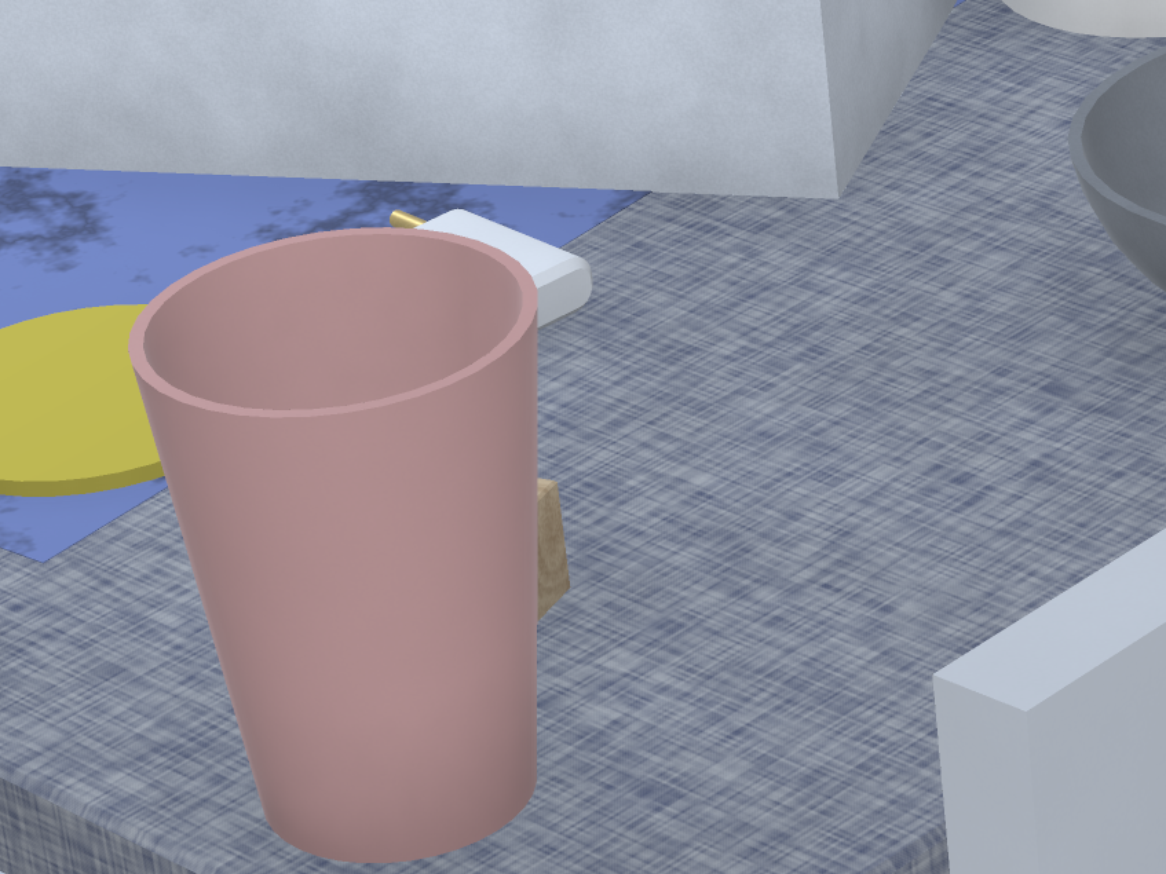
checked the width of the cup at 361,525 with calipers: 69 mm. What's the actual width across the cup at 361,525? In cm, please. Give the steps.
True size = 6.9 cm (given)
There's nothing to calculate: the width is 6.9 cm.
